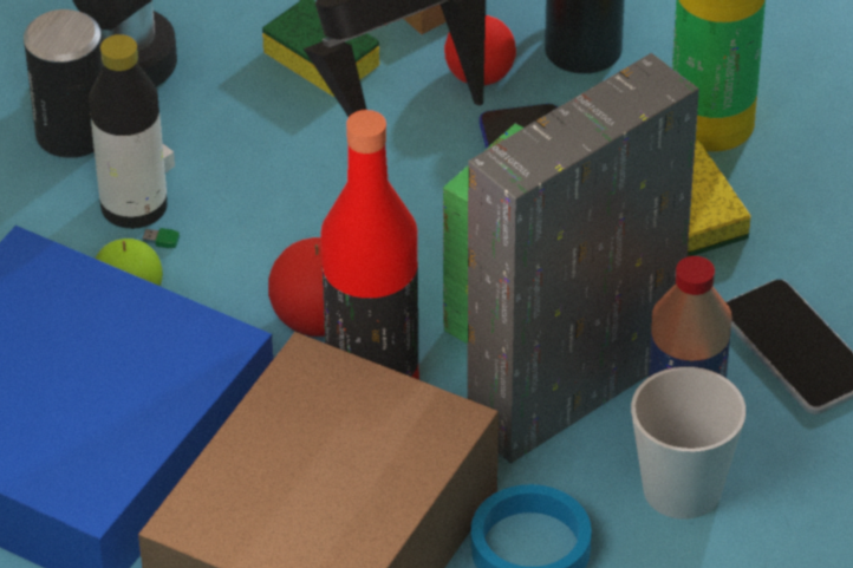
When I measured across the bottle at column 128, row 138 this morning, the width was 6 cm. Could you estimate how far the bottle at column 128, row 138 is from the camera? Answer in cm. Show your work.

Physical size = 6.0 cm (your figure)
Endpoints: (94, 135), (159, 128)
Apparent size = √((159 − 94)² + (135 − 128)²) = 65 px
Focal length ≈ 3540 px
Depth = focal length × physical size / apparent size = 3540 × 6.0 / 65 = 326.8 cm
